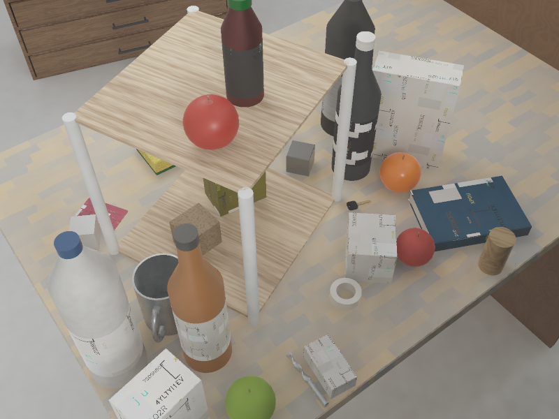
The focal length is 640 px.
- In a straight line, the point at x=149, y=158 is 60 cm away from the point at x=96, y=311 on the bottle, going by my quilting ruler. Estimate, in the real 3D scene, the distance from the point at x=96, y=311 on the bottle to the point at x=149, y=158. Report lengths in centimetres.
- 60 cm.
